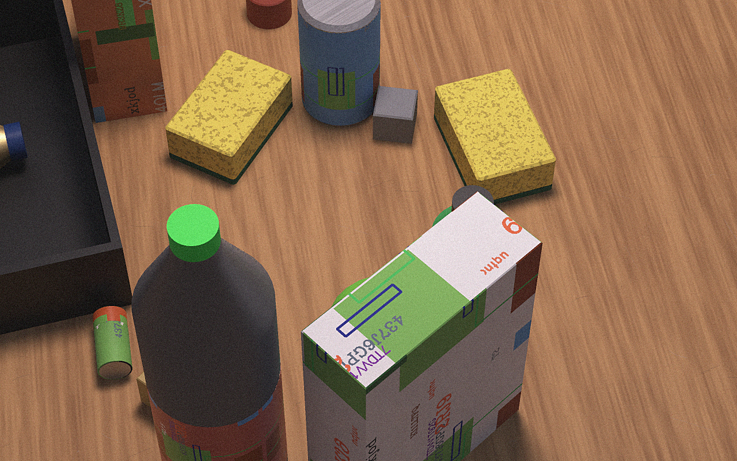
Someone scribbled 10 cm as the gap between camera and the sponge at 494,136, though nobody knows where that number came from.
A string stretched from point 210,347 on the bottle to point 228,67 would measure 45 cm.
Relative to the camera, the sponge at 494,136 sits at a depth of 136 cm.
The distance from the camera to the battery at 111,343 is 126 cm.
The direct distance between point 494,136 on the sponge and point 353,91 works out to 12 cm.
